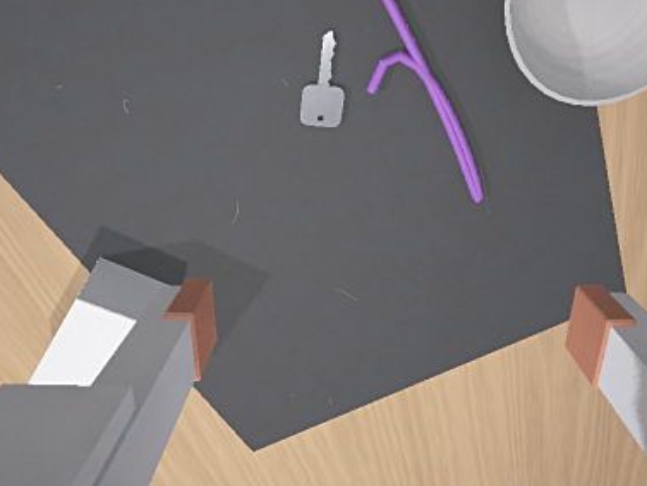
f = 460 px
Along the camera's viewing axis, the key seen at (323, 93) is 27 cm out.
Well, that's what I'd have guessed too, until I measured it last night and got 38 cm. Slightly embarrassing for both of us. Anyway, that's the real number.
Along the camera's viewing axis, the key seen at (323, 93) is 38 cm out.
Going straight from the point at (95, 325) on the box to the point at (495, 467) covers 61 cm.
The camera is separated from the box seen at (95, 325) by 42 cm.
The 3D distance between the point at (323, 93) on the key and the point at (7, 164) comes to 27 cm.
